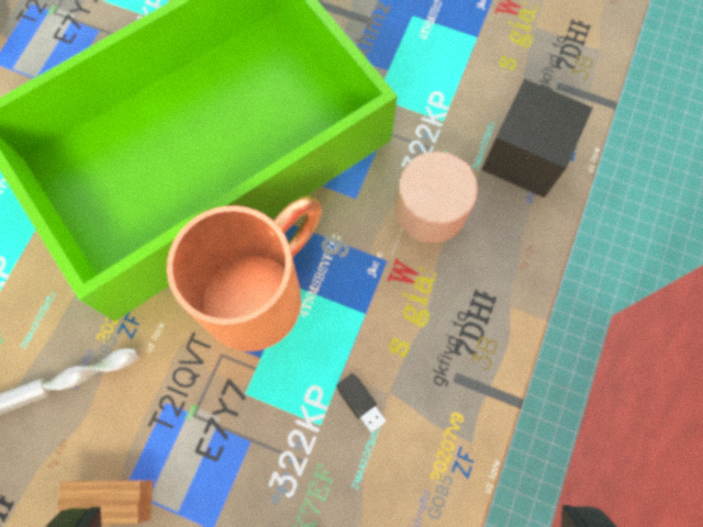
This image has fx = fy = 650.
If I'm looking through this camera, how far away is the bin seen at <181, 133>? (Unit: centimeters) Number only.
48.6
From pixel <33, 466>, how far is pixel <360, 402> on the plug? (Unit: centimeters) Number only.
21.4
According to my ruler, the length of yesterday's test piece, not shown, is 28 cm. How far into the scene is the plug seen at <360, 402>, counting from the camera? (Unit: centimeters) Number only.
42.4
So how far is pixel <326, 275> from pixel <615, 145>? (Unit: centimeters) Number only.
126.6
